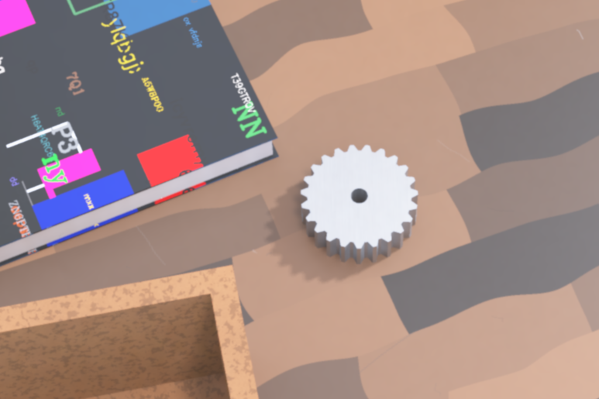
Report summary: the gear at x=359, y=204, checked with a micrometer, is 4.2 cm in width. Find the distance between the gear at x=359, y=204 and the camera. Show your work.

Actual size ≈ 4.2 cm (given)
Endpoints: (301, 204), (416, 204)
Apparent size = 416 − 301 = 115 px
Focal length ≈ 1760 px
Distance = focal length × actual size / apparent size = 1760 × 4.2 / 115 = 64.3 cm
